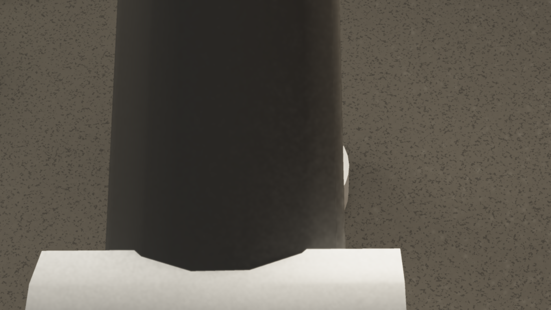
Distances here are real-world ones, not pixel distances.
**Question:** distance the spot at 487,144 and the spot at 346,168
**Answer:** ~11.6 centimetres.

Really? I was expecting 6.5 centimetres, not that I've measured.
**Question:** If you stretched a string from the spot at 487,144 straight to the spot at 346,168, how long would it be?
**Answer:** ~11.6 centimetres.

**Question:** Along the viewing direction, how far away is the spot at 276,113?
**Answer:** ~33.1 centimetres.

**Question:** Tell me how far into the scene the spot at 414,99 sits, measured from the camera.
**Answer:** ~106.7 centimetres.

